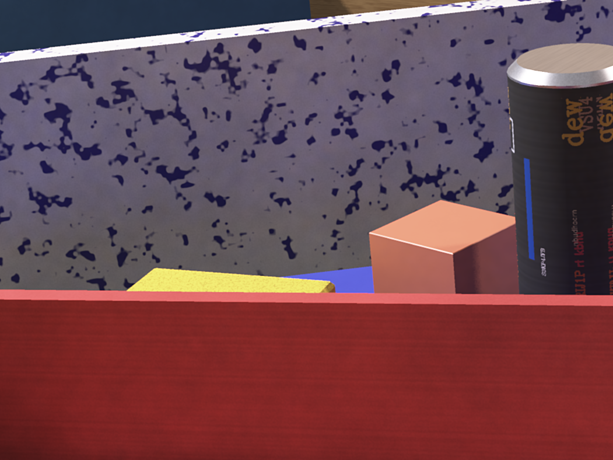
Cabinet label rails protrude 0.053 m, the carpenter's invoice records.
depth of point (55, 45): 2.03 m
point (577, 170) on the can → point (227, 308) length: 0.154 m
